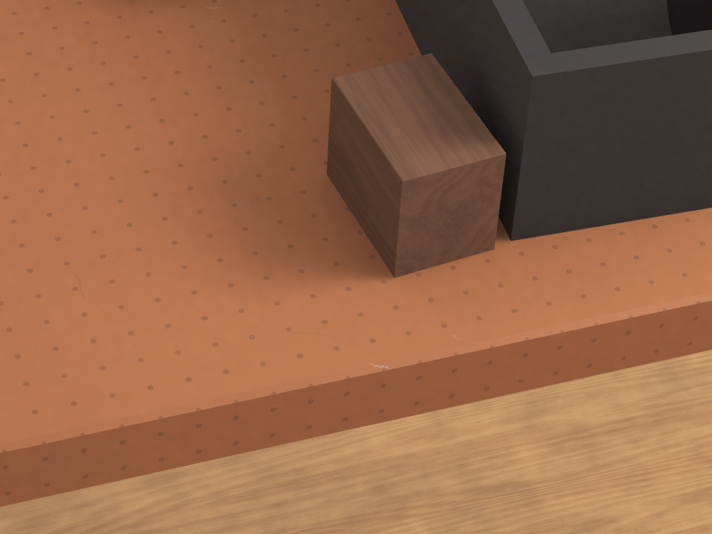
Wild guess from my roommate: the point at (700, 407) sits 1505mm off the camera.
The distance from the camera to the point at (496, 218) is 778mm.
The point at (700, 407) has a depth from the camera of 2009mm.
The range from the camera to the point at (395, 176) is 749mm.
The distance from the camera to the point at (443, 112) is 771mm.
